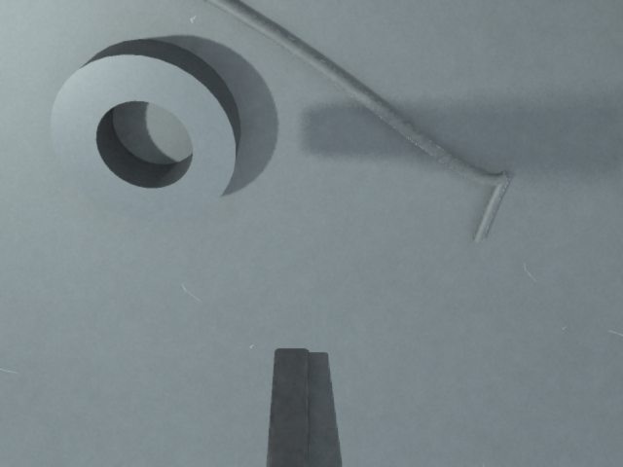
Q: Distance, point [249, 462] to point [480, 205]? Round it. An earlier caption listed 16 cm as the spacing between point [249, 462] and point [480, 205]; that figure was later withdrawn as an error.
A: The distance is about 21 cm.
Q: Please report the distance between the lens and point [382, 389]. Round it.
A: About 28 cm from the camera.
